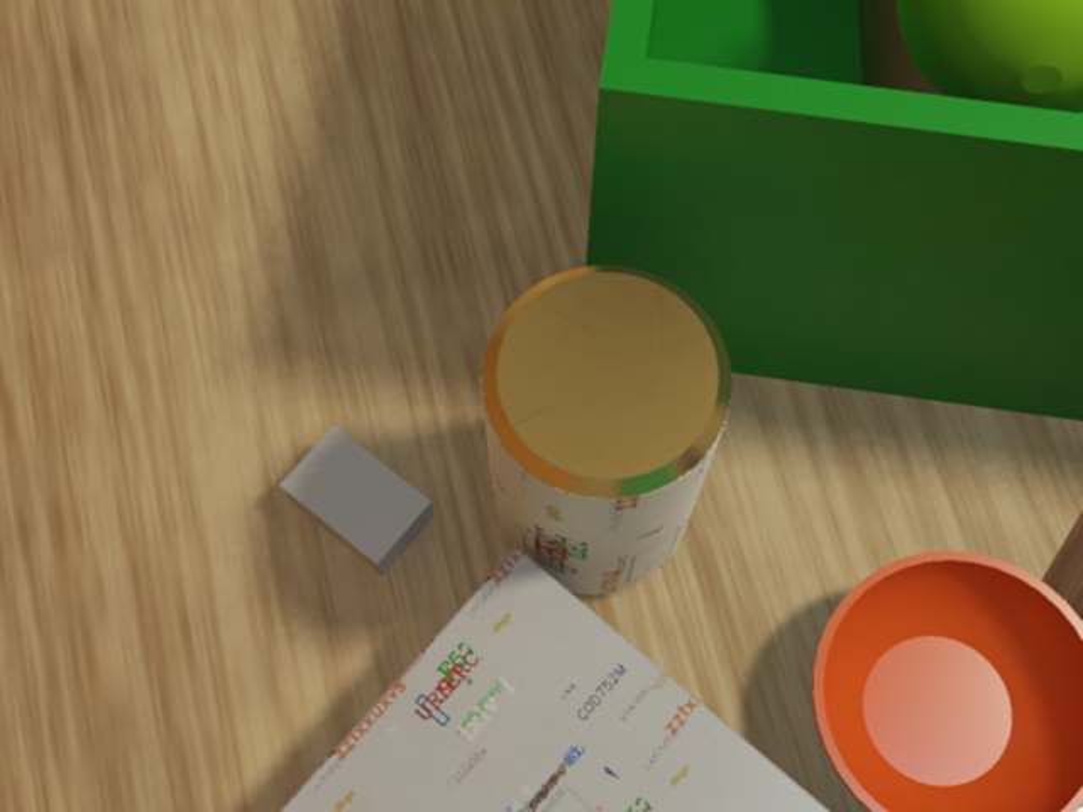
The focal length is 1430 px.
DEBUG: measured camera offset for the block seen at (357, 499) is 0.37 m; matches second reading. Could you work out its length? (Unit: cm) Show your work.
Distance from the camera = 37.0 cm (your figure)
Edges: (306, 457), (410, 541)
Size in the image = √((410 - 306)² + (541 - 457)²) = 134 px
True size = distance from the camera · size in the image / focal length = 37.0 · 134 / 1430 = 3.5 cm
